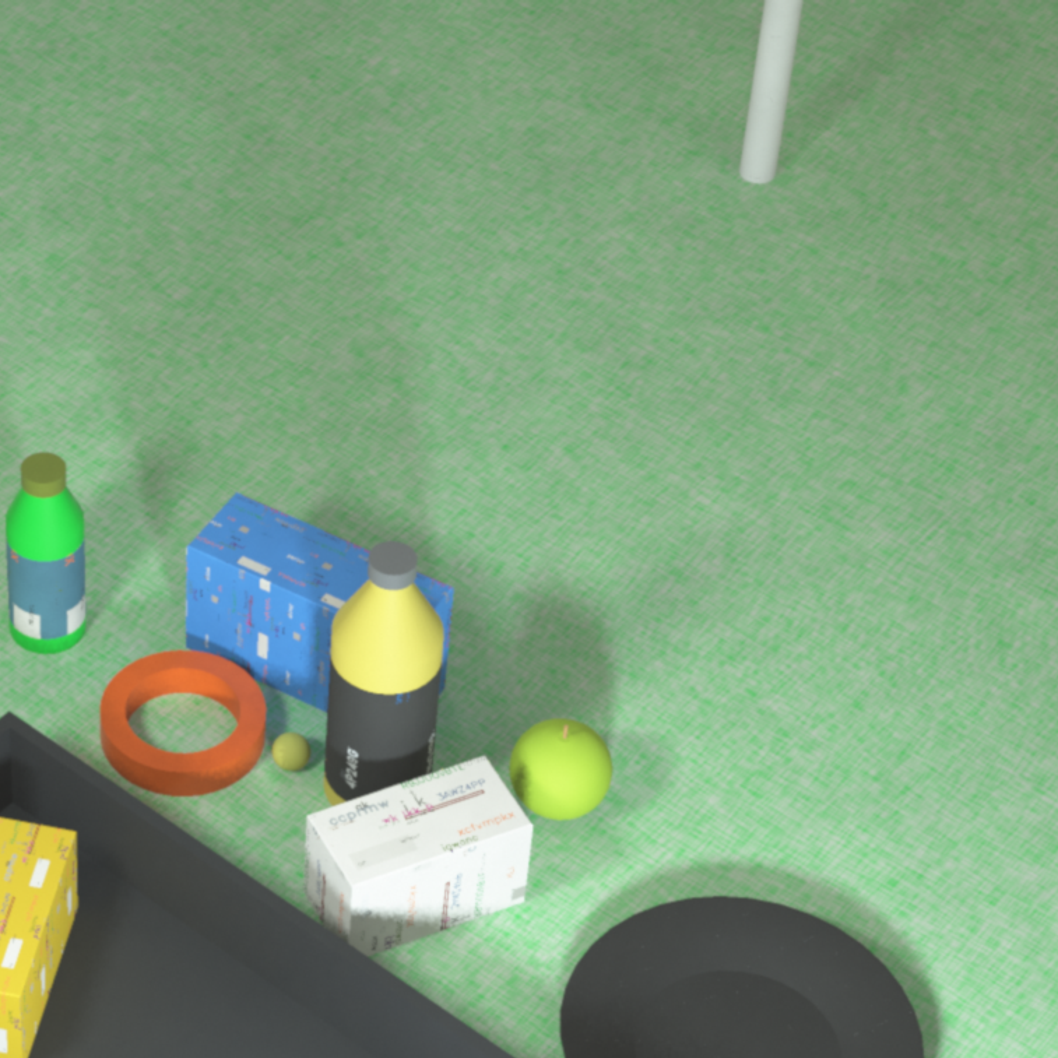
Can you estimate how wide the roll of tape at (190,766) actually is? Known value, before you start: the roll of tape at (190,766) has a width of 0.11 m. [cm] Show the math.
Actual size ≈ 11.0 cm (your figure)
Answer: 11.0 cm
